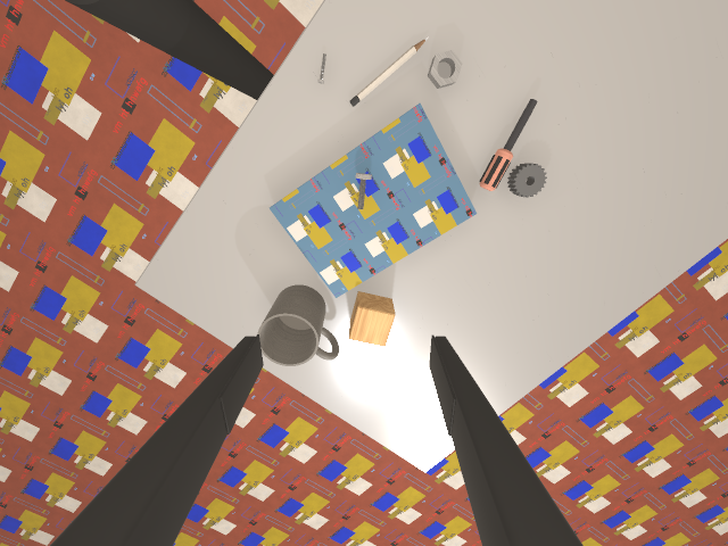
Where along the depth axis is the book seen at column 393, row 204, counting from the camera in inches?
15.8 in.
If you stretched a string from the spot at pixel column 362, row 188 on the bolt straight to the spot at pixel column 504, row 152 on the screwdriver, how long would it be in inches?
7.1 in.
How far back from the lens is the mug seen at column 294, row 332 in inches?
18.9 in.
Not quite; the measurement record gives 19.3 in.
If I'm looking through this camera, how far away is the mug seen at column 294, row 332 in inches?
19.3 in.
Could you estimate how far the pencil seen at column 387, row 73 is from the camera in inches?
14.8 in.
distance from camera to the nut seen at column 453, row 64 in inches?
14.5 in.
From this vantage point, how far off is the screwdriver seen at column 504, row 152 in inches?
15.5 in.
